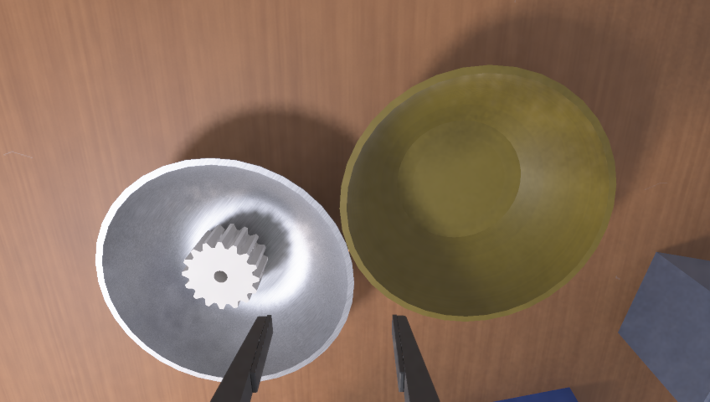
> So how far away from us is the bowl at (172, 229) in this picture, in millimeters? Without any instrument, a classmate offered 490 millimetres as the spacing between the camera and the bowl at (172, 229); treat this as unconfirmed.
approx. 233 millimetres
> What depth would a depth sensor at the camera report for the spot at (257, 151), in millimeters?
approx. 225 millimetres
